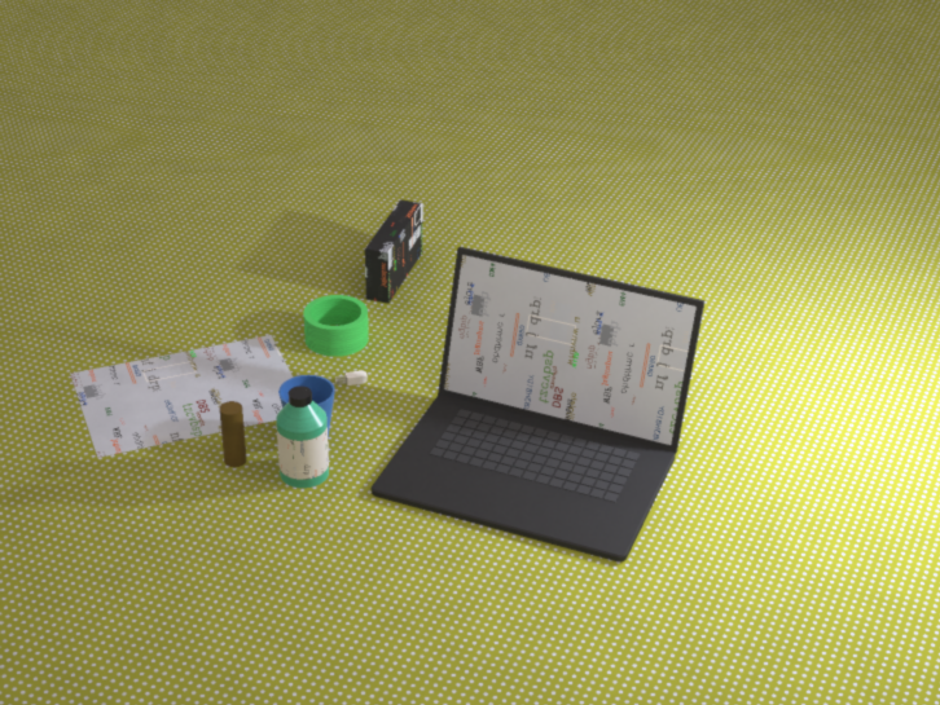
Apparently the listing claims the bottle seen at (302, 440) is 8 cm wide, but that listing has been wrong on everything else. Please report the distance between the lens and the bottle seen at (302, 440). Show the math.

Physical size ≈ 6.3 cm
Endpoints: (277, 437), (326, 435)
Size in the image = √((326 − 277)² + (437 − 435)²) = 49 px
Focal length ≈ 1620 px
Distance from the camera = focal length × physical size ÷ size in the image = 1620 × 6.3 ÷ 49 = 208.3 cm
